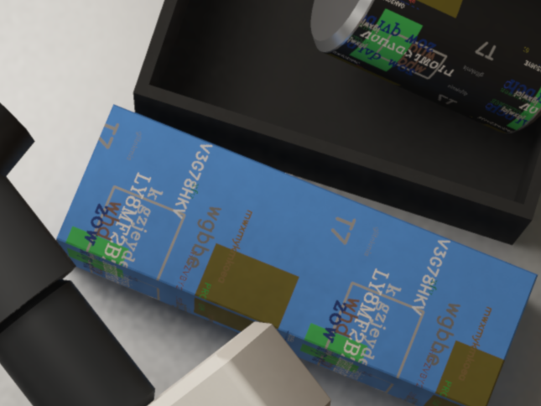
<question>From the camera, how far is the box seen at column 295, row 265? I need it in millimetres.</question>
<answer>1224 millimetres</answer>
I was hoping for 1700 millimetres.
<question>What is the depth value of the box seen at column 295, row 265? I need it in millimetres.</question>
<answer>1224 millimetres</answer>
